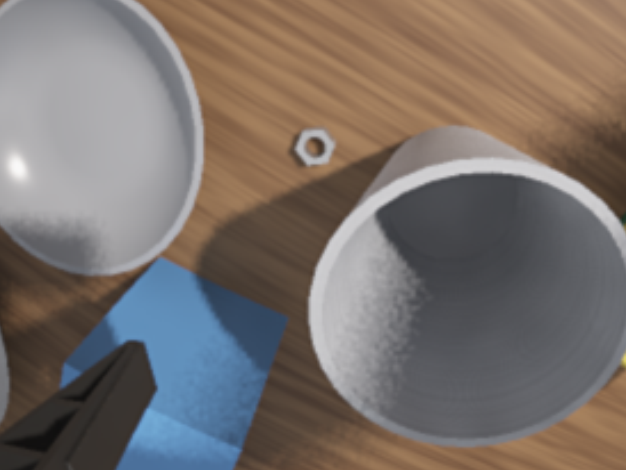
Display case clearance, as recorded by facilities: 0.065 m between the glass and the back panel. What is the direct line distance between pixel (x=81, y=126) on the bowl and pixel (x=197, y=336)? Roughly 0.099 m.
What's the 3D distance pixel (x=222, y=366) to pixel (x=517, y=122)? I'd say 0.141 m.
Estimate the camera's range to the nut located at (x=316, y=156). It's roughly 0.215 m from the lens.
